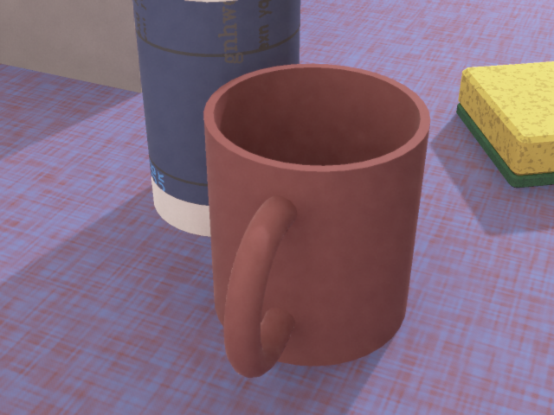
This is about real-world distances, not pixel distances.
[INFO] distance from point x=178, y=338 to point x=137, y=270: 4.1 centimetres
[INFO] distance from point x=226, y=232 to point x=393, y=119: 6.9 centimetres
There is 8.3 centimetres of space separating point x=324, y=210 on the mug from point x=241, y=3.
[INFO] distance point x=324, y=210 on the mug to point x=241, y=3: 8.3 centimetres
